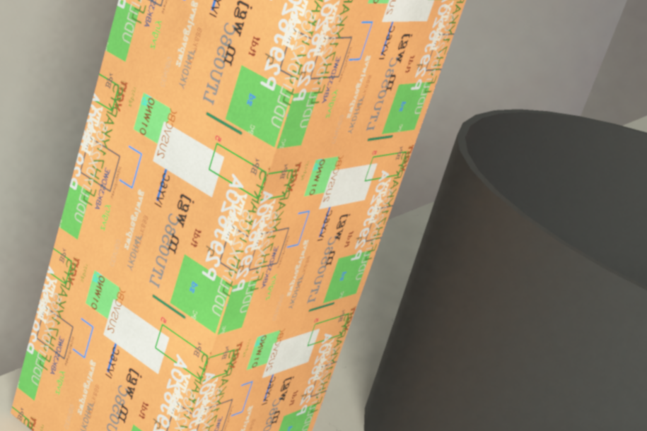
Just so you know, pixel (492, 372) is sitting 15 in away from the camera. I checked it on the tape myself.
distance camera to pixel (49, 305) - 14.8 in.
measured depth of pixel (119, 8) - 13.7 in.
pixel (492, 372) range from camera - 15 in.
